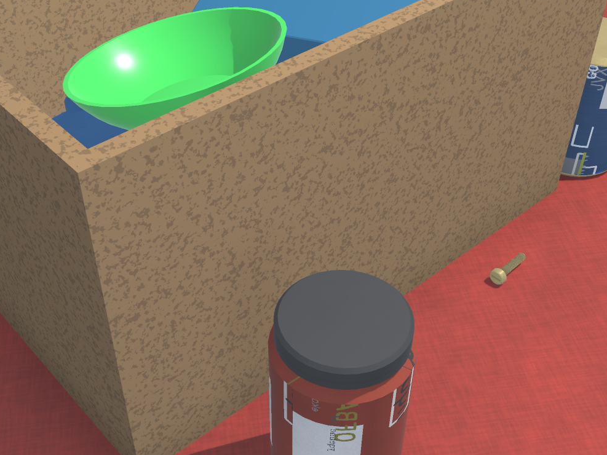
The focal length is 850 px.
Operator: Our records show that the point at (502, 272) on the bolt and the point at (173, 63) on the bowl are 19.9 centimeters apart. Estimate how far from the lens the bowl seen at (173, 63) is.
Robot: approx. 39.7 centimeters
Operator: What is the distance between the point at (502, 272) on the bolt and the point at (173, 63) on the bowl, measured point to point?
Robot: 19.9 centimeters
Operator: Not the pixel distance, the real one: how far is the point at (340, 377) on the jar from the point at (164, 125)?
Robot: approx. 10.1 centimeters
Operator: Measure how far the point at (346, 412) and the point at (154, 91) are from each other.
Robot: approx. 18 centimeters
